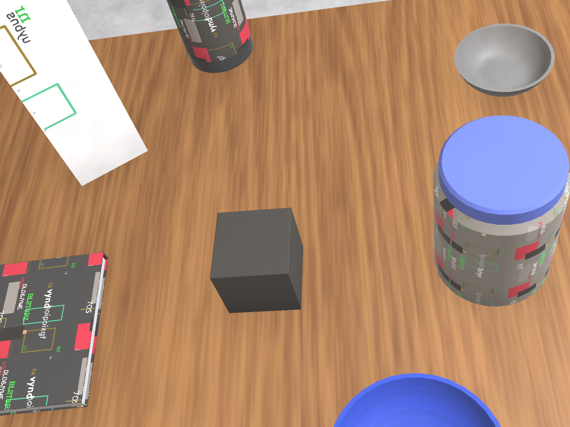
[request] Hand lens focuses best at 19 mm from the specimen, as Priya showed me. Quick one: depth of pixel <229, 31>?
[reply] Along the camera's viewing axis, pixel <229, 31> is 669 mm out.
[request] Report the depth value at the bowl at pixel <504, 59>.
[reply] The camera sees the bowl at pixel <504, 59> at a depth of 637 mm.
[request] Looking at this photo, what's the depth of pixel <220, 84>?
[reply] The distance from the camera to pixel <220, 84> is 693 mm.
